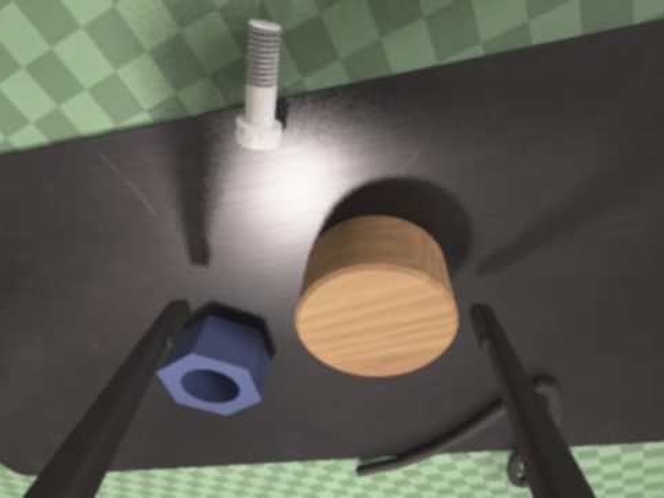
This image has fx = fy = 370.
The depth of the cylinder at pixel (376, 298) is 11.1 centimetres.
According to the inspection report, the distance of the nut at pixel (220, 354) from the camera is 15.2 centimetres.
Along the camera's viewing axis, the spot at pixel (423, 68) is 10 centimetres out.
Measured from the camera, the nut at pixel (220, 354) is 15.2 centimetres away.
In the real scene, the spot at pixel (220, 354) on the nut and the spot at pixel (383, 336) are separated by 7 centimetres, point to point.
